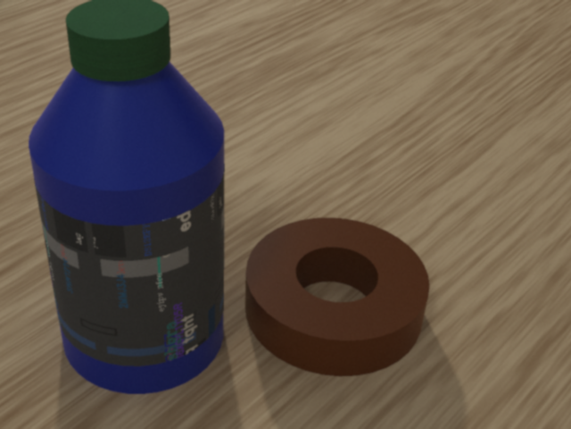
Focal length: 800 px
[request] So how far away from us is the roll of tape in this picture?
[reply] Around 28.8 centimeters
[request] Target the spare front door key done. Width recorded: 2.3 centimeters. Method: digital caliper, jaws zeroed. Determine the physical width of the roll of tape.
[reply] Around 6.7 centimeters
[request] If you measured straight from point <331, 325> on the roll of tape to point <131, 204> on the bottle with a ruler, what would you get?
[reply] Around 9.5 centimeters
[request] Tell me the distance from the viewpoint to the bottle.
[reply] Around 23.5 centimeters
